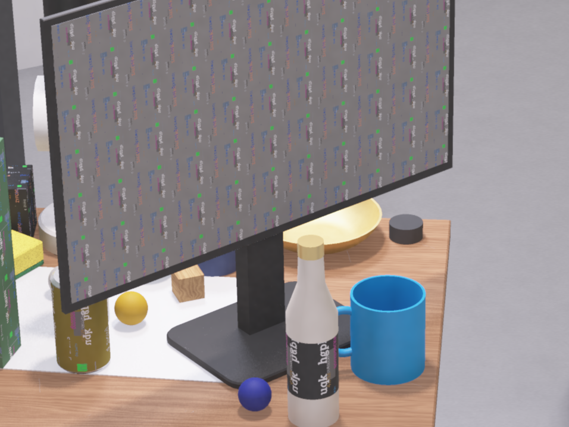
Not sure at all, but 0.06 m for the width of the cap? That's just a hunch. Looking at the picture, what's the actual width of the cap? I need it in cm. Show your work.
Depth ~ 301.6 cm
Endpoints: (389, 229), (422, 229)
Apparent size = 422 - 389 = 33 px
Focal length ~ 2270 px
Physical size = depth * apparent size / focal length = 301.6 * 33 / 2270 = 4.4 cm
